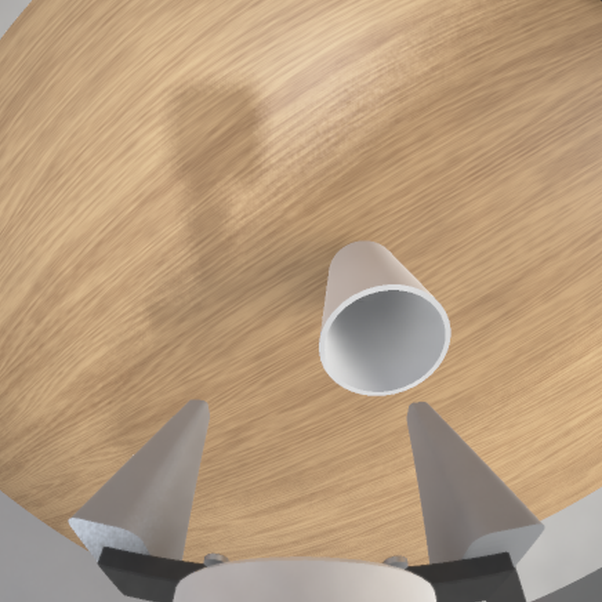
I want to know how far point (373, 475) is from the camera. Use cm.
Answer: About 39.5 centimetres.
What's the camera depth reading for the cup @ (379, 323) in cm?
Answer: About 26.4 centimetres.
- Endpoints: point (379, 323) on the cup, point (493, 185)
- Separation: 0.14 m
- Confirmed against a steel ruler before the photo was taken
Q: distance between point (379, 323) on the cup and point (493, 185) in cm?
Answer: 14 centimetres.
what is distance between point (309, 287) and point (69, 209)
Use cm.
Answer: About 20.9 centimetres.
